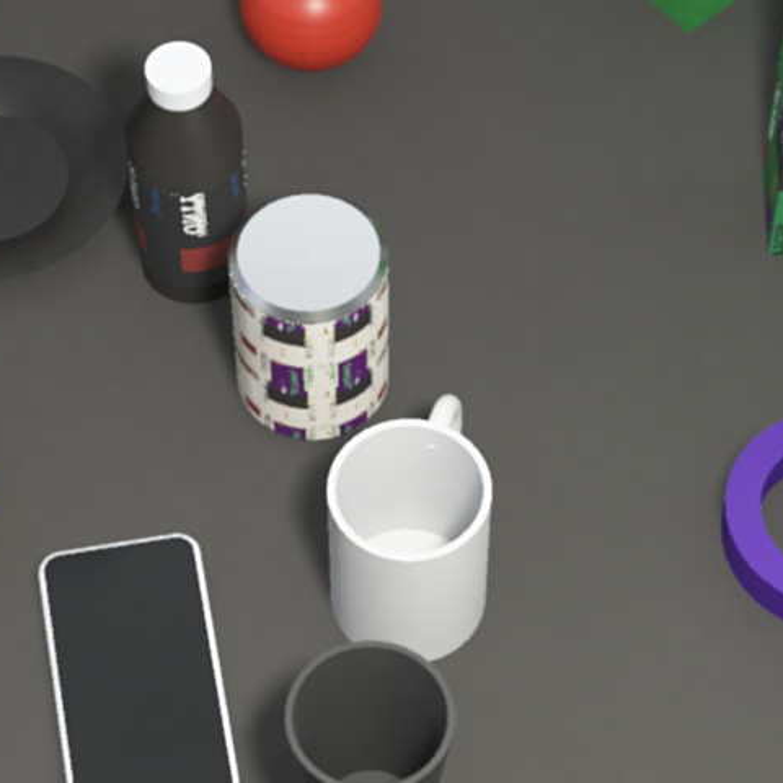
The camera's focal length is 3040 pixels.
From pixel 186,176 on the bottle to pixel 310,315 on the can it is 0.1 m.
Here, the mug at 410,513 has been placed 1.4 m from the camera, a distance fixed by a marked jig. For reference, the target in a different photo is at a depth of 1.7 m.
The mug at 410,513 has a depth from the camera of 1.4 m.
